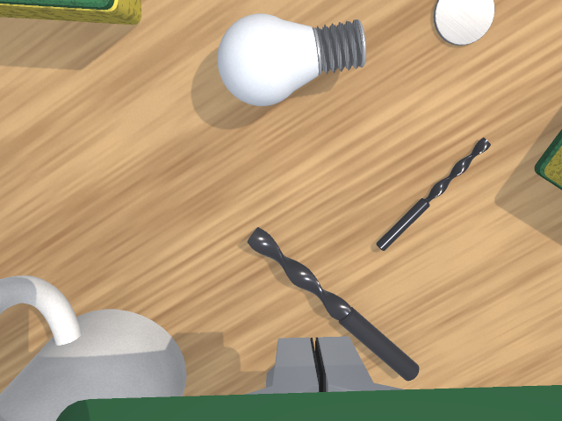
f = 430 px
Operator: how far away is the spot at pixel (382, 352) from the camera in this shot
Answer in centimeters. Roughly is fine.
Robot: Around 19 cm.
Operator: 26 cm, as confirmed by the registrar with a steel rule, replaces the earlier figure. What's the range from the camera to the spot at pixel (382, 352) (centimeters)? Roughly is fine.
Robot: 26 cm.
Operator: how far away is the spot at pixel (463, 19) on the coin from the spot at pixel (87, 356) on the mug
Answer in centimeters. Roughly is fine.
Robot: Around 26 cm.
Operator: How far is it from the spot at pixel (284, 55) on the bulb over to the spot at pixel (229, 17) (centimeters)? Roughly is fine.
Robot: Around 5 cm.
